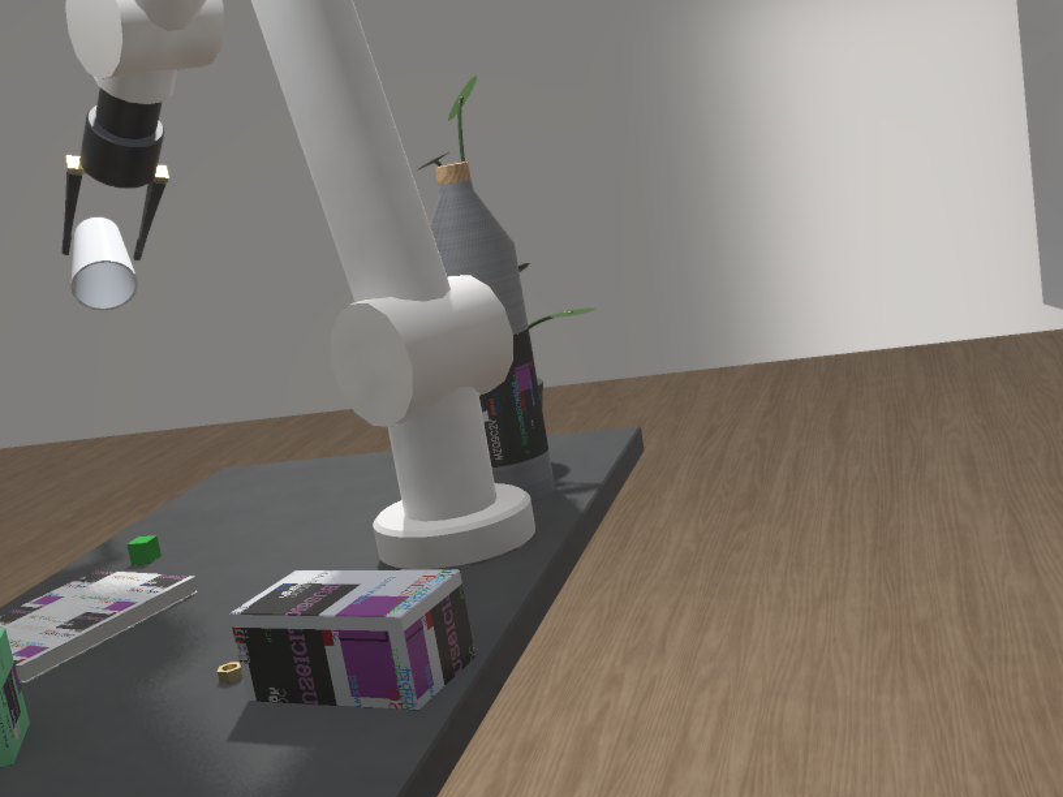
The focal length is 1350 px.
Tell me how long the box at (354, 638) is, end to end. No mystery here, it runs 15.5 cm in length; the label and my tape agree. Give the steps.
Actual size ≈ 15.5 cm (your figure)
There's nothing to calculate: the length is 15.5 cm.
